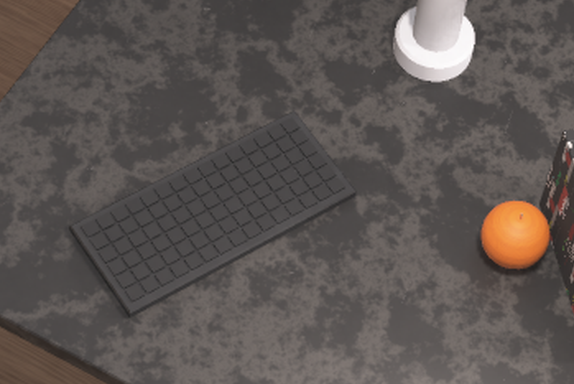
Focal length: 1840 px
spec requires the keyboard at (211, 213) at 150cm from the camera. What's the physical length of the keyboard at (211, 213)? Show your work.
Distance from the camera ≈ 207.8 cm
Endpoints: (99, 271), (324, 150)
Span in pixels = sqrt((324 - 99)^2 + (271 - 150)^2) = 255 px
True span = distance from the camera * span in pixels / focal length = 207.8 * 255 / 1840 = 28.8 cm
